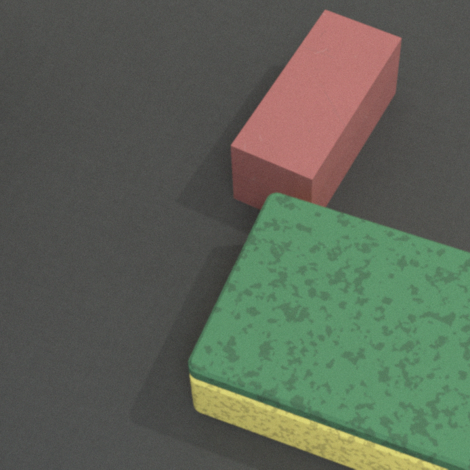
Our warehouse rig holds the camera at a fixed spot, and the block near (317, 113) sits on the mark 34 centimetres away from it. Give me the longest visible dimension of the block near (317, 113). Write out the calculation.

Depth = 34.0 cm (given)
Edges: (258, 208), (370, 26)
Apparent size = sqrt((370 - 258)^2 + (208 - 26)^2) = 214 px
Focal length ≈ 1220 px
Actual size = depth * apparent size / focal length = 34.0 * 214 / 1220 = 6.0 cm
